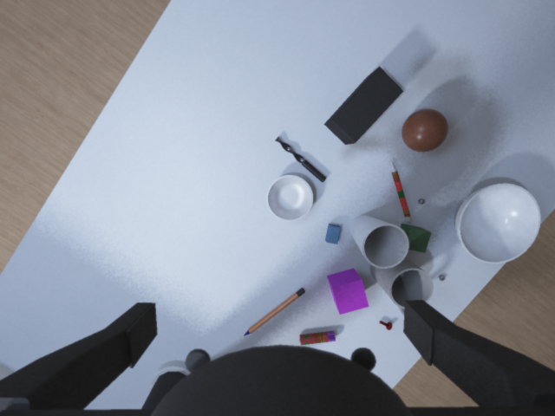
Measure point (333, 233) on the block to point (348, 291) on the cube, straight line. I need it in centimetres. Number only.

9.9

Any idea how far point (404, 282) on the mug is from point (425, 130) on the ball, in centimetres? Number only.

26.2

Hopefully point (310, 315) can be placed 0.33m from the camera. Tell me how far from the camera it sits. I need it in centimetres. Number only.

56.6

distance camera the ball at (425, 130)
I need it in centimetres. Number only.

44.8

